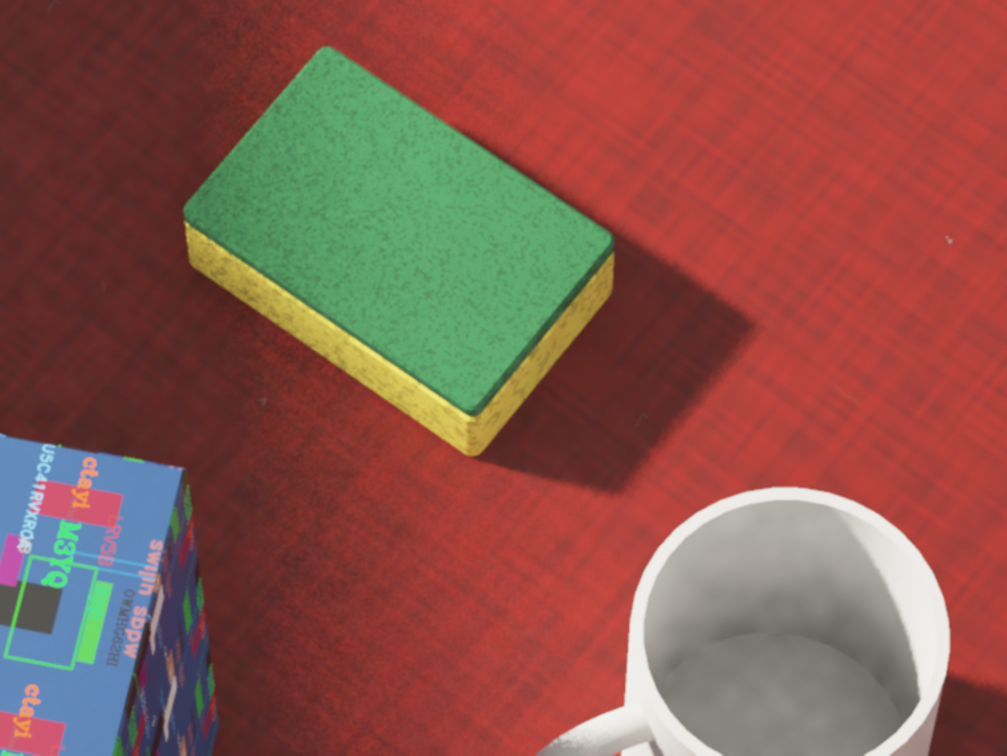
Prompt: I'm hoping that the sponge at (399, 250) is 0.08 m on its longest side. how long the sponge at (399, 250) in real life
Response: about 0.1 m

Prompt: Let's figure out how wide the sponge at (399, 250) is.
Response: about 0.07 m

